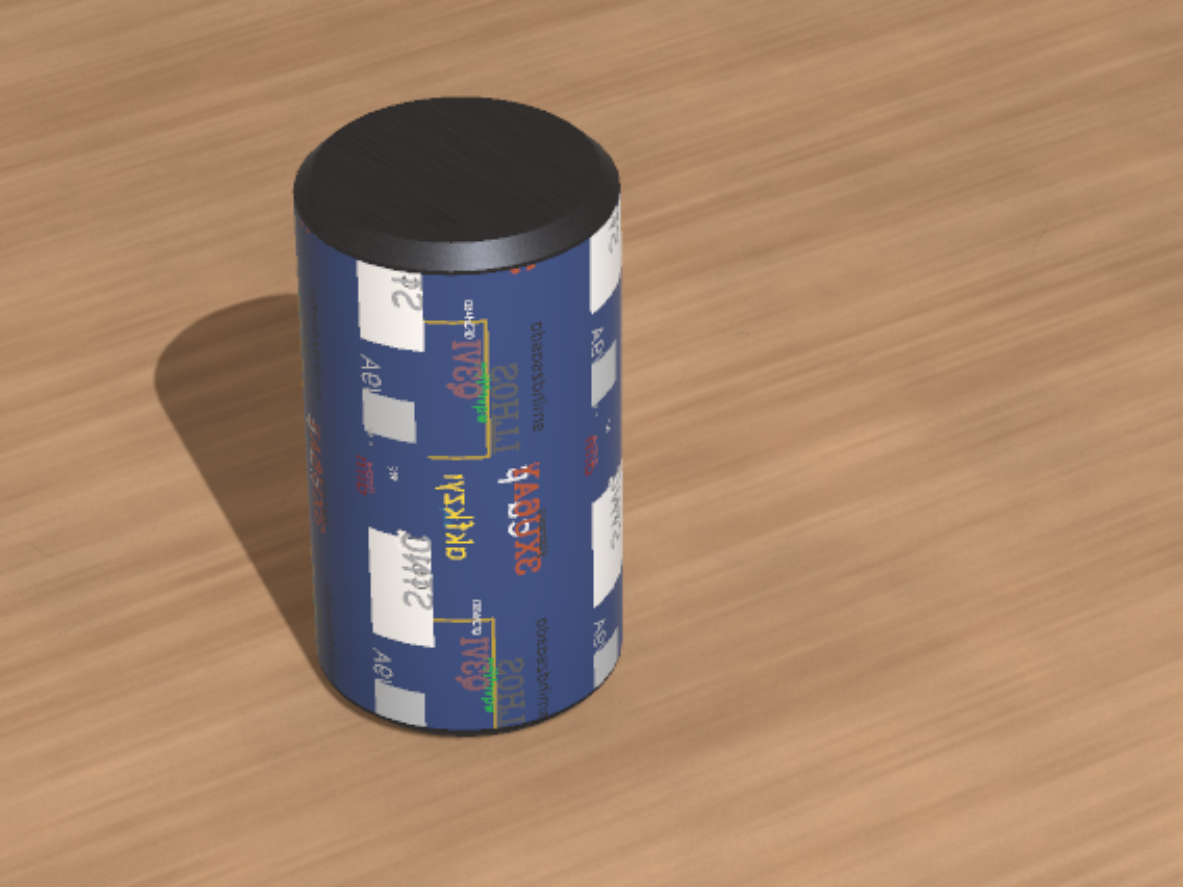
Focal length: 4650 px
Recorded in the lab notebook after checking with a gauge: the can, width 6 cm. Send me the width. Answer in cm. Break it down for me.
True size ≈ 6.0 cm (given)
So the width is 6.0 cm.
